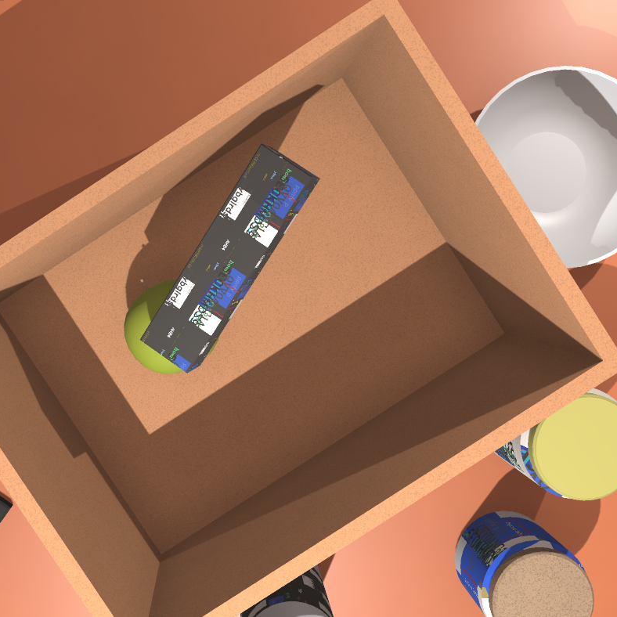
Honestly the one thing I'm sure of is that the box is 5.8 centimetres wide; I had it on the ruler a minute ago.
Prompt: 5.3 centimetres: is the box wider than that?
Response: yep

